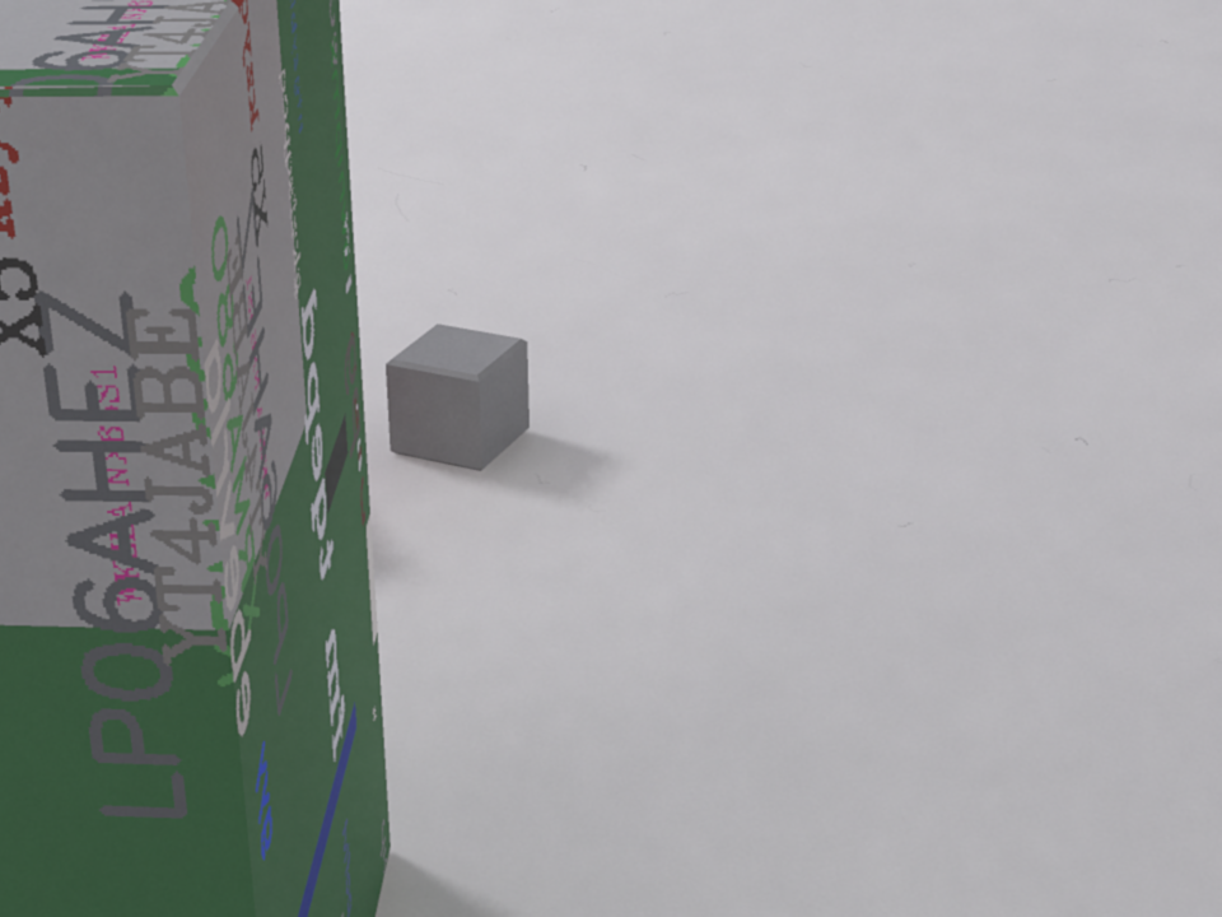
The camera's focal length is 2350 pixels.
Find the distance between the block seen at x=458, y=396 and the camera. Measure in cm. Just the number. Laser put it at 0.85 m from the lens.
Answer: 85
